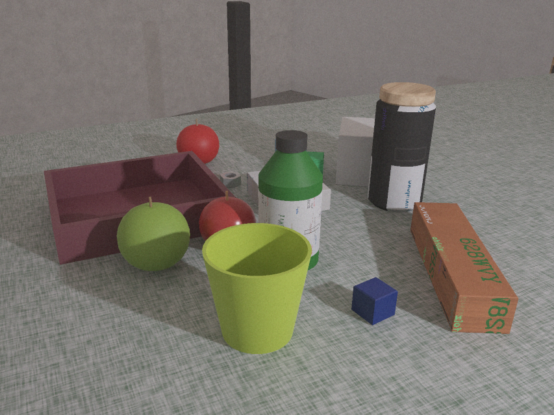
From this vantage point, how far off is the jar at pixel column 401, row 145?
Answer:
Roughly 0.609m
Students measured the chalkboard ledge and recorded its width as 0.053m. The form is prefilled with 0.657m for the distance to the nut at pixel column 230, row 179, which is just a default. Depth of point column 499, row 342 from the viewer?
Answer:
Roughly 0.433m
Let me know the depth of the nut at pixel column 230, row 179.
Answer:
Roughly 0.708m
